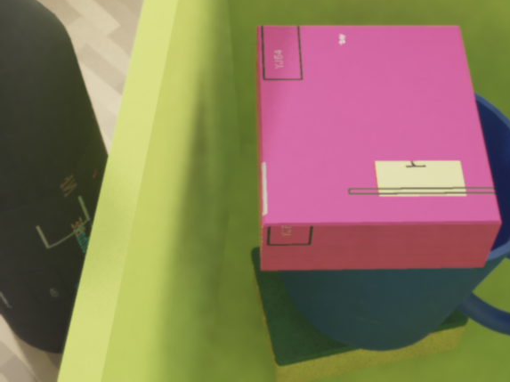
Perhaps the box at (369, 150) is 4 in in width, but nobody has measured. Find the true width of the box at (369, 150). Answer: ~3 in
